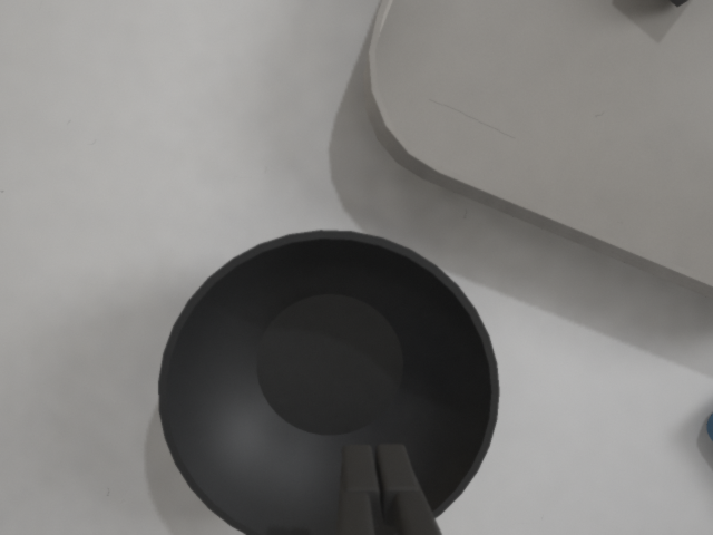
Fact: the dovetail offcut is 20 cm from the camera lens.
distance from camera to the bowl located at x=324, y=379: 17.8 cm
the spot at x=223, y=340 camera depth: 16 cm
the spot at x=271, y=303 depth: 16.7 cm
